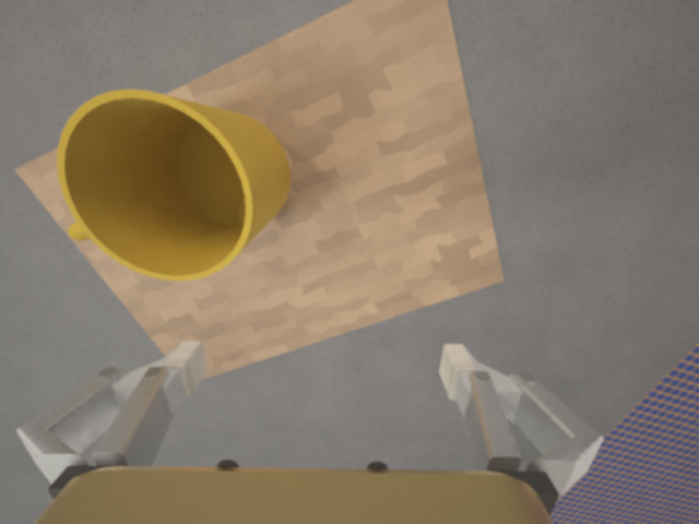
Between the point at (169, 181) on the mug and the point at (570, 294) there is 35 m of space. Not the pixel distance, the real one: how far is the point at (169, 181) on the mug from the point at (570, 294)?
Roughly 34.6cm. The 35 m figure must have the wrong number or unit.
